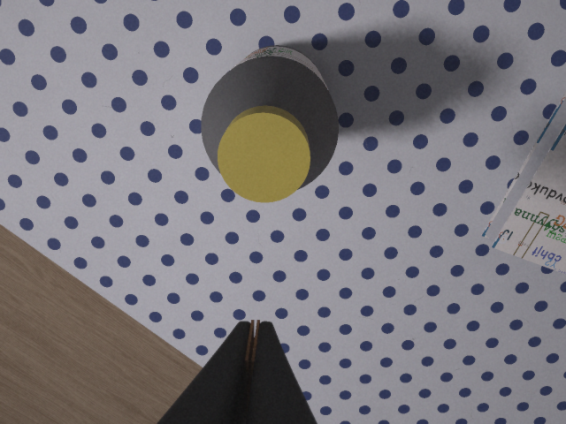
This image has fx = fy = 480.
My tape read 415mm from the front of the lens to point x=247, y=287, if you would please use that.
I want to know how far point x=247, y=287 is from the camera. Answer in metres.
I'll go with the given 0.415 meters.
